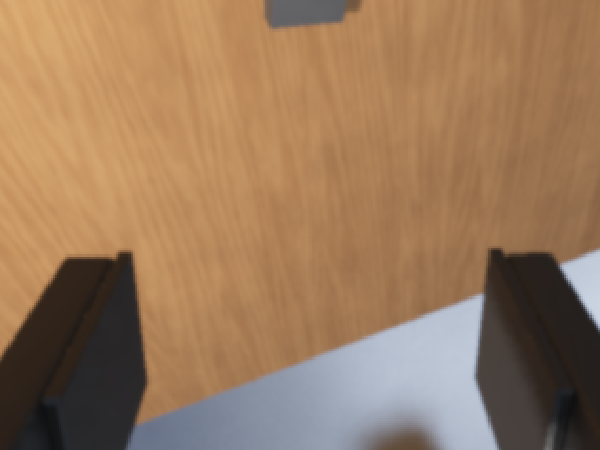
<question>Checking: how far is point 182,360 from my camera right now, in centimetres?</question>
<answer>62</answer>
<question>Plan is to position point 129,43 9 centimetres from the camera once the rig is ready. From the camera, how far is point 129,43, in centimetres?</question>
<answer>37</answer>
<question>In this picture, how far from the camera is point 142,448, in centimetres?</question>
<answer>221</answer>
